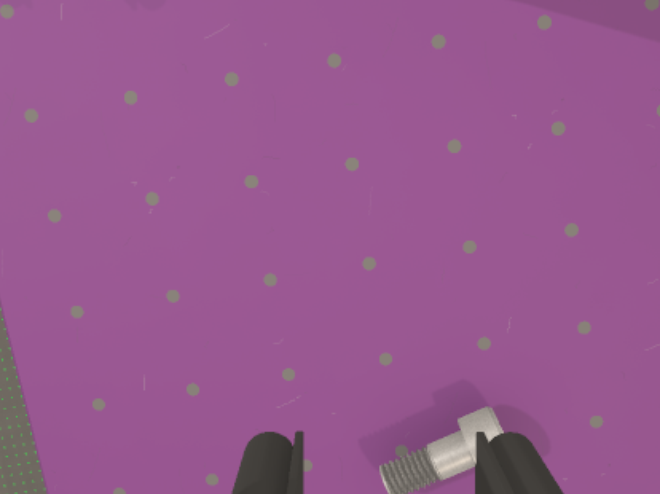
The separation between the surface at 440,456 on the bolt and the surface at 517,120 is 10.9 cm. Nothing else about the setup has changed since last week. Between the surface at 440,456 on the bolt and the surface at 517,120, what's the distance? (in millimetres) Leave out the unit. 109
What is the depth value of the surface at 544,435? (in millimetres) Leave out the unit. 261
